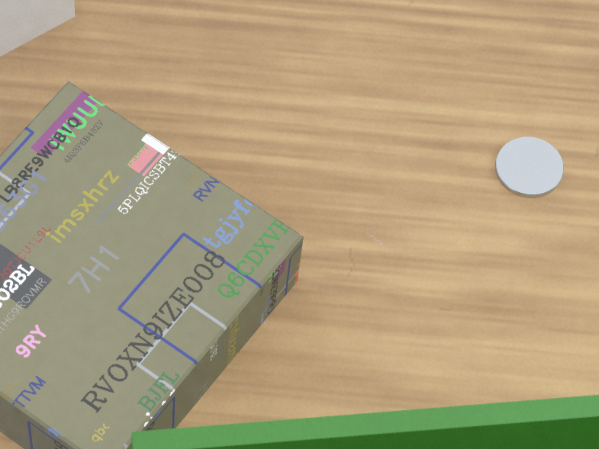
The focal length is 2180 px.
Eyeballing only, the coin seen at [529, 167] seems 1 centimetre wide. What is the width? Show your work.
Distance from the camera ≈ 60.5 cm
Endpoints: (495, 167), (563, 167)
Span in the image = 563 − 495 = 68 px
Actual span = distance from the camera × span in the image ÷ focal length = 60.5 × 68 ÷ 2180 = 1.9 cm
